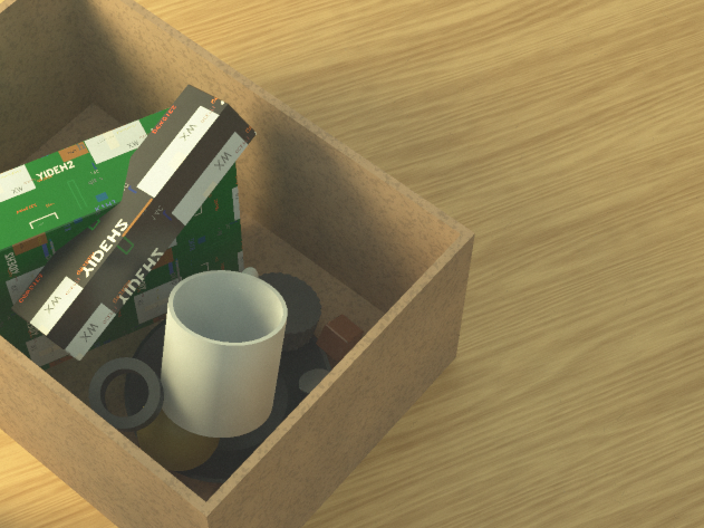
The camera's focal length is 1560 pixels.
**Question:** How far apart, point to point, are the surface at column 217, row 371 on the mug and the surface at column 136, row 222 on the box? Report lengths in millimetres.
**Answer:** Around 110 millimetres

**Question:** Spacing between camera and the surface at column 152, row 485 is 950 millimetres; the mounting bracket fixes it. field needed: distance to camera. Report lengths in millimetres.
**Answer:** 950 millimetres

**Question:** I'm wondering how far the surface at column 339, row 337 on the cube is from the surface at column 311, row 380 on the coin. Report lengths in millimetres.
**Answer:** Around 37 millimetres

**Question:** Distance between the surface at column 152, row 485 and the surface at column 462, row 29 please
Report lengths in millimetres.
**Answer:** Around 556 millimetres

